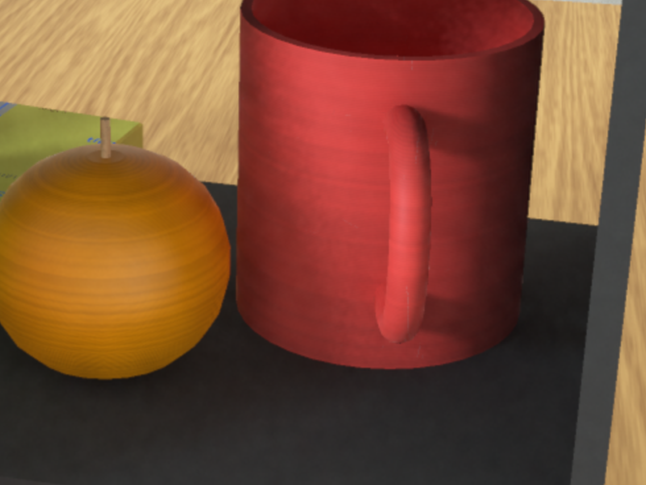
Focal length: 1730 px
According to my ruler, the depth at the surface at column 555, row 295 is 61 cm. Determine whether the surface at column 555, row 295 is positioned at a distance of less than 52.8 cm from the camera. no
